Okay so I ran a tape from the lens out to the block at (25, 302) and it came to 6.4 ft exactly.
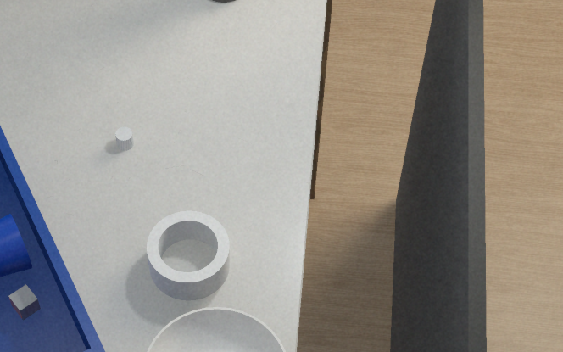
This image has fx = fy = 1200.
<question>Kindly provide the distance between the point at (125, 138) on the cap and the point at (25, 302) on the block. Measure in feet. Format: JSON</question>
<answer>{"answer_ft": 1.2}</answer>
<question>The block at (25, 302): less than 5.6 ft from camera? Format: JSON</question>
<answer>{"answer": false}</answer>
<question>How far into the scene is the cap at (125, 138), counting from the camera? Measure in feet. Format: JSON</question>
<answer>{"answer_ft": 7}</answer>
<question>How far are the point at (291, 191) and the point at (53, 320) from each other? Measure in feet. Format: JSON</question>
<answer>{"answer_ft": 1.6}</answer>
